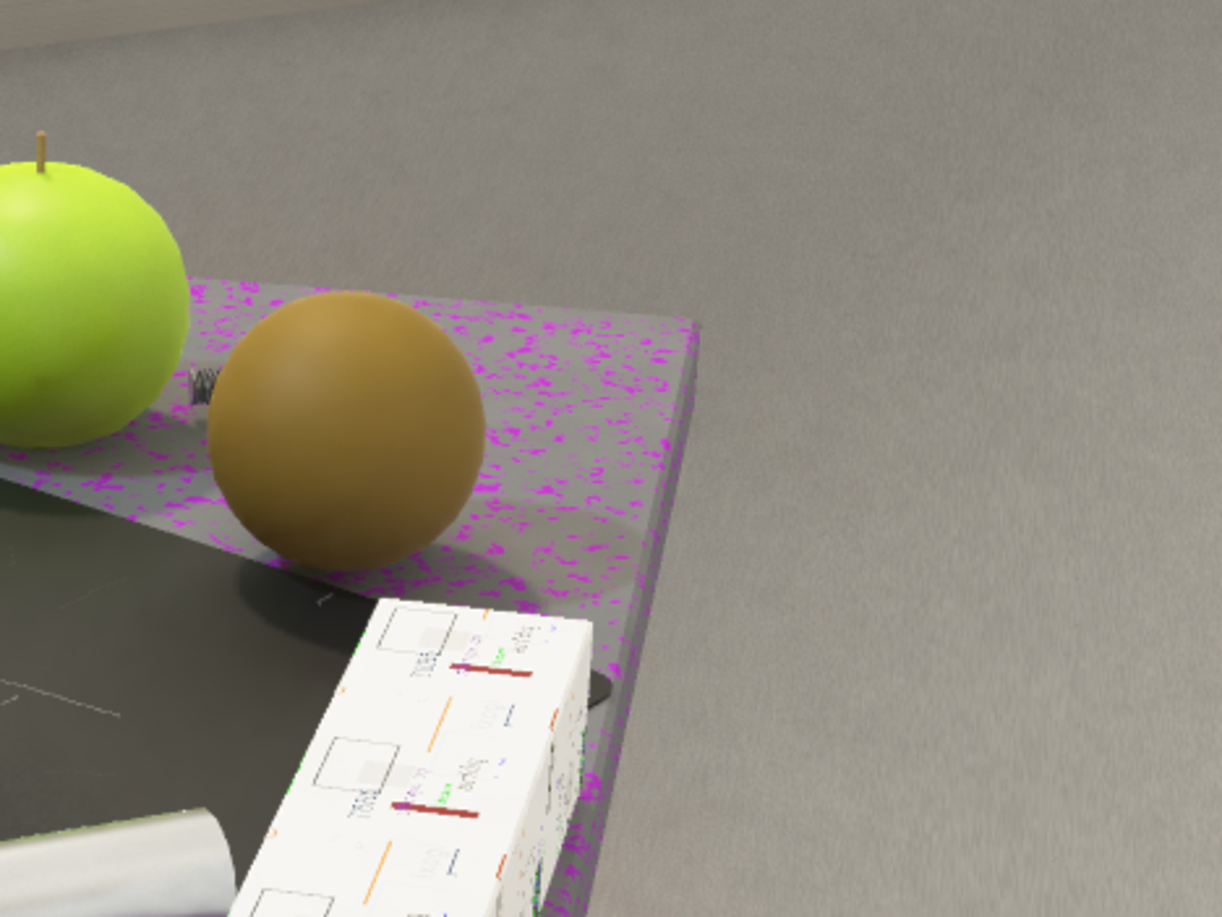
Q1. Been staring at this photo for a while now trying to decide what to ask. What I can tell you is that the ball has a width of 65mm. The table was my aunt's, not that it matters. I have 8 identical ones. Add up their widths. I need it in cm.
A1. 52cm

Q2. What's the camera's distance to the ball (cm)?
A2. 91.6cm

